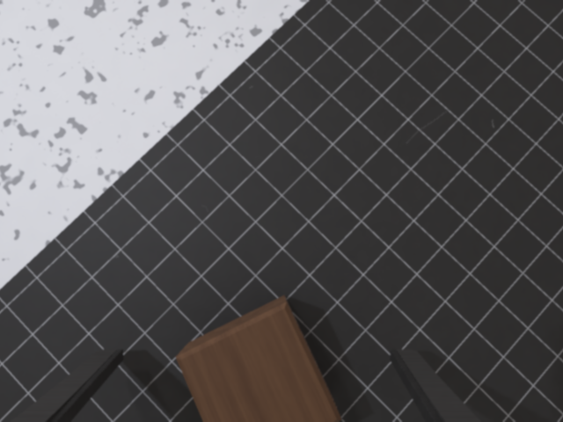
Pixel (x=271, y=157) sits 14.1 cm from the camera.
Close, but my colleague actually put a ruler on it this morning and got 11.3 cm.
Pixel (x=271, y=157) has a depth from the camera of 11.3 cm.
